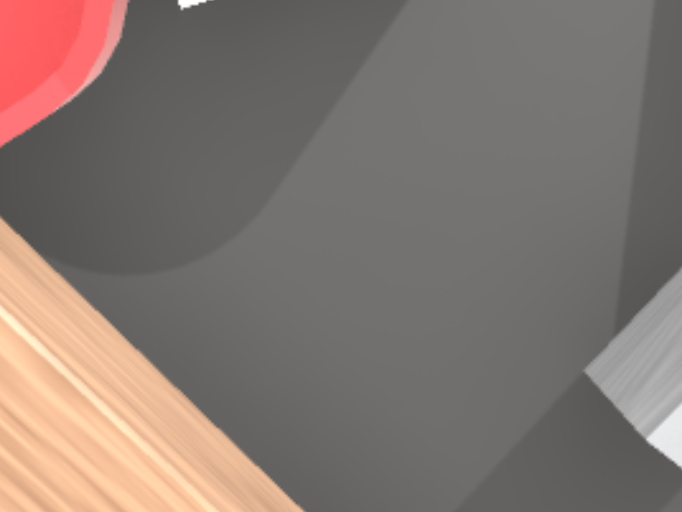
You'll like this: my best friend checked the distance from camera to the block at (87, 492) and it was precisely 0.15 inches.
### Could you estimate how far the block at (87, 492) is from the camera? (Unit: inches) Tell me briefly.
That 0.15 inches doesn't fit this picture. I'd estimate 8.2 inches.

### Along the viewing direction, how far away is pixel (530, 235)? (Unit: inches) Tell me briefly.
9.8 inches, roughly.

